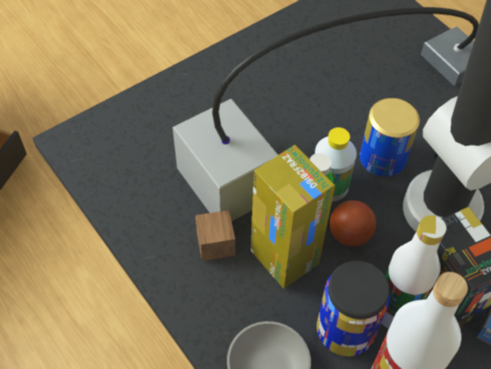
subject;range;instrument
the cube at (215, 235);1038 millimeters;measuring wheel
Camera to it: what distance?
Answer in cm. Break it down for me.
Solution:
Depth = 103.8 cm, as given
Answer: 103.8 cm
